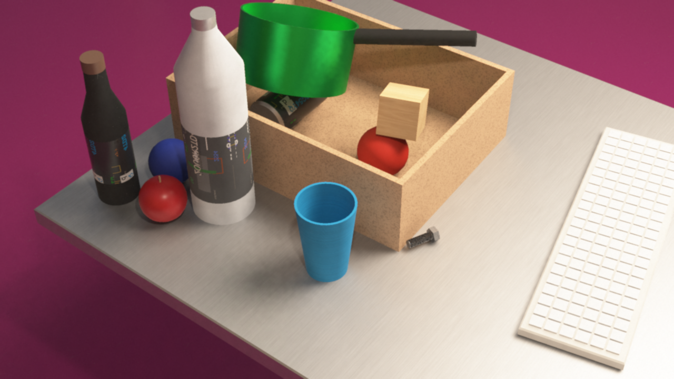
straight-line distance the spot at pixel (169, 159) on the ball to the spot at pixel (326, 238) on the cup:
29.1 cm
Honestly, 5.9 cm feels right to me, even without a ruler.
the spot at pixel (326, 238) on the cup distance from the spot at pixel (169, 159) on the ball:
29.1 cm
